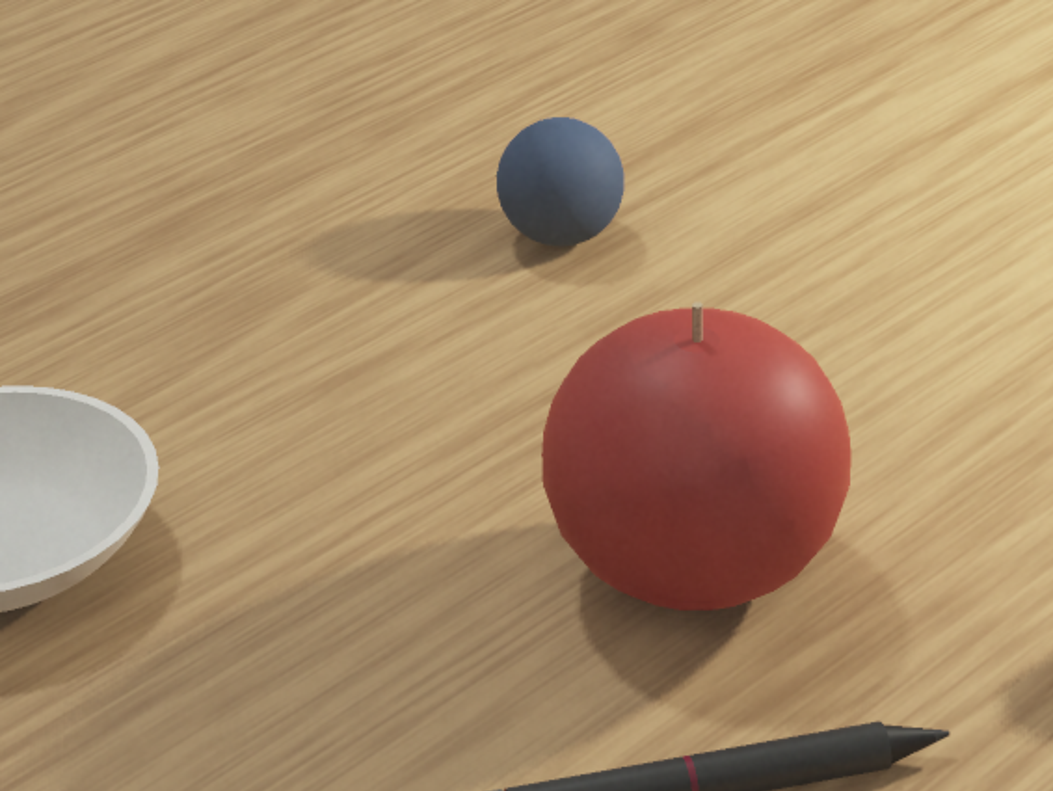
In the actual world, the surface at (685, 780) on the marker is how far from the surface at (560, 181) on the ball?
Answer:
approx. 24.4cm
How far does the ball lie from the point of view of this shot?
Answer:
approx. 78cm
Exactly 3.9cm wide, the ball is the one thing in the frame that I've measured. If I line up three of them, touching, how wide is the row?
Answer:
11.7cm
